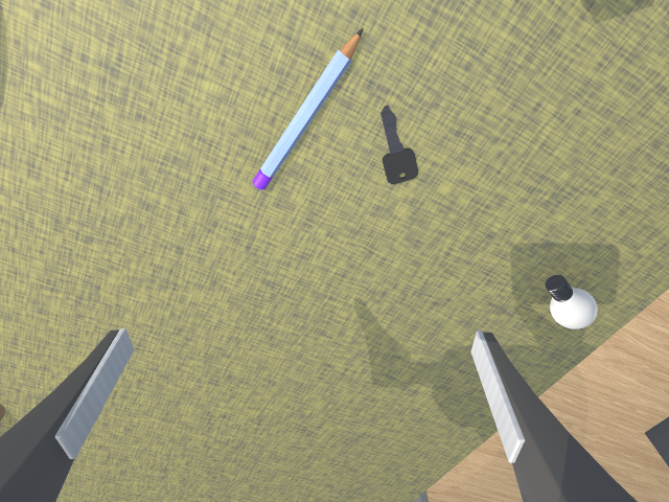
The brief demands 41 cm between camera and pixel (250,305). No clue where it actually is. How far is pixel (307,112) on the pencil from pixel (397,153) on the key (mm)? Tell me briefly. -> Close to 58 millimeters.
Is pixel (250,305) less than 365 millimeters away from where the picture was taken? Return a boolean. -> true
